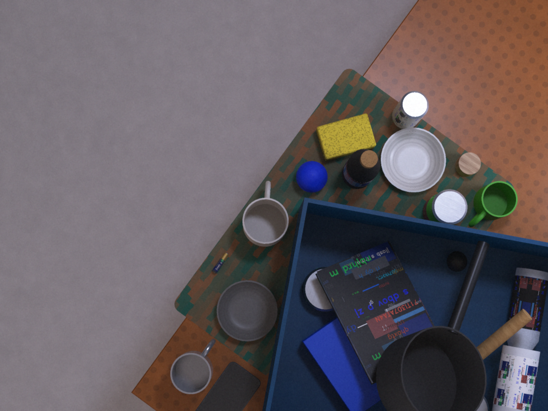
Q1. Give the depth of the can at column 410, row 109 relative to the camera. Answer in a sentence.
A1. The depth is 2.14 metres.

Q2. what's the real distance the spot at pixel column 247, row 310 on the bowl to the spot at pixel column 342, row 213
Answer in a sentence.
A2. The distance is about 0.28 metres.

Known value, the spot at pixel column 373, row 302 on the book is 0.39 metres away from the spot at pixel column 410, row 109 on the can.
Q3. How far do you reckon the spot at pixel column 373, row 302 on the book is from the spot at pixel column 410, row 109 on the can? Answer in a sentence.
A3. I get 0.39 metres.

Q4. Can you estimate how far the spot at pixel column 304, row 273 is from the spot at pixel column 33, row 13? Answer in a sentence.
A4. It comes to 1.45 metres.

